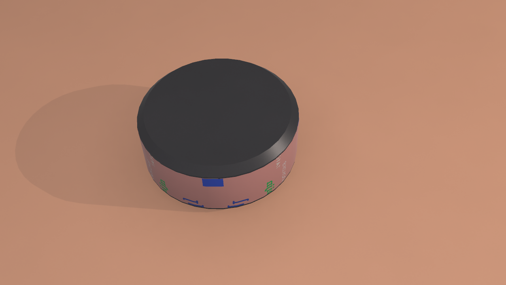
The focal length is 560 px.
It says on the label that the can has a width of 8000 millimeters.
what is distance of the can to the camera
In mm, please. 279 millimeters
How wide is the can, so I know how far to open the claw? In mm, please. It looks closer to 81 millimeters, so I'd double-check that 8000 millimeters.
